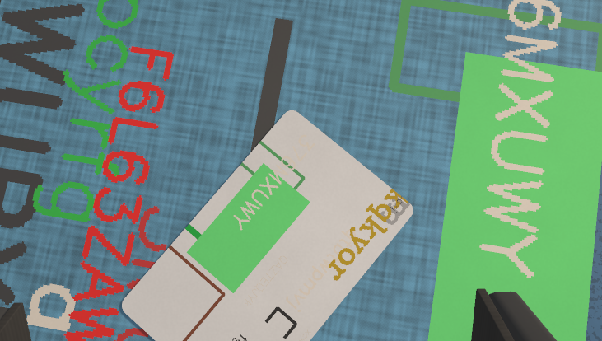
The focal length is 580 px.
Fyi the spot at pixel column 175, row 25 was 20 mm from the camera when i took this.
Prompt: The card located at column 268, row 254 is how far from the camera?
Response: 18.8 cm.

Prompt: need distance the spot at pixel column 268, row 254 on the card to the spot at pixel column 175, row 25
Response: 8.6 cm.

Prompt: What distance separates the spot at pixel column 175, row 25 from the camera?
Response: 20 mm can't be right. It looks like about 20.3 cm.

